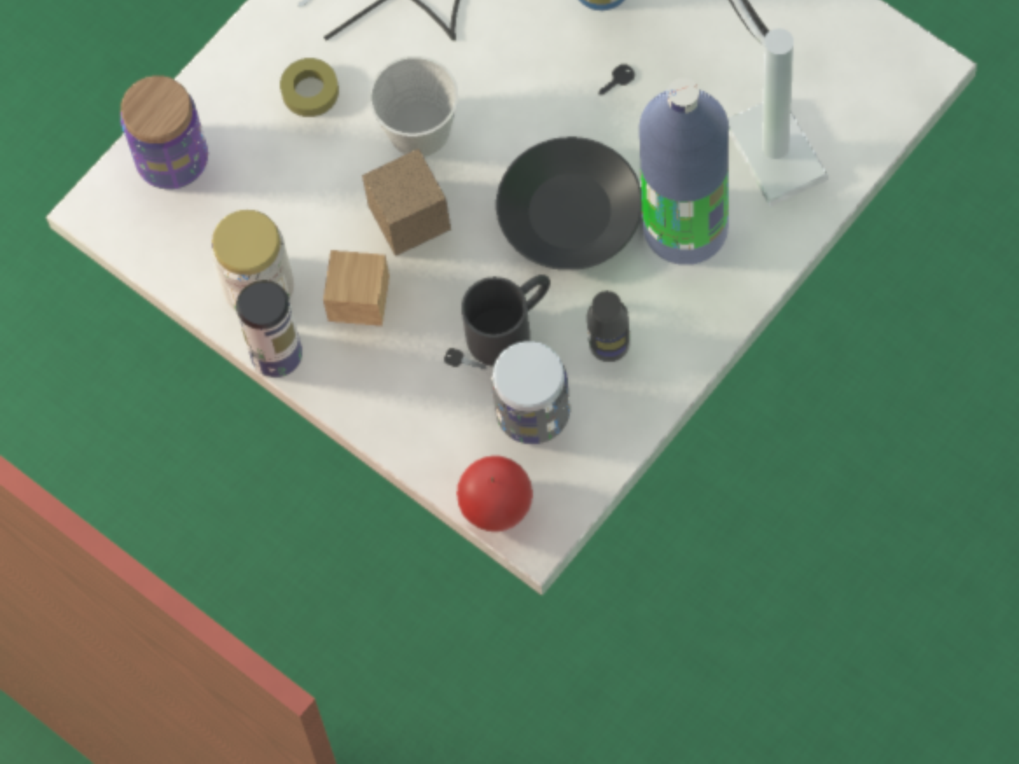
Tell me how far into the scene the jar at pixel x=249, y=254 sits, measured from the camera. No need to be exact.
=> 3.7m
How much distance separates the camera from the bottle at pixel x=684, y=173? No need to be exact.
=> 3.6m
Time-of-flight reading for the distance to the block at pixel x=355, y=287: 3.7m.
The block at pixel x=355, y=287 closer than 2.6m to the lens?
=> nope
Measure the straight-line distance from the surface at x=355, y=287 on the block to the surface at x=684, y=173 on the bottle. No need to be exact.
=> 0.4m
